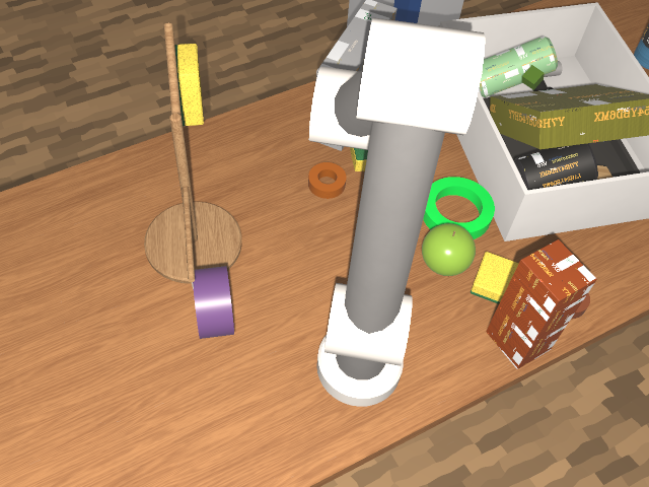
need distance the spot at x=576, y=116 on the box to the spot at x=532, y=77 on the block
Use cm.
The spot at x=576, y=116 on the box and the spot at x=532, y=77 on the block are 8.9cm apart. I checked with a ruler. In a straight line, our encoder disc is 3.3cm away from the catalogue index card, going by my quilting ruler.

8.9cm

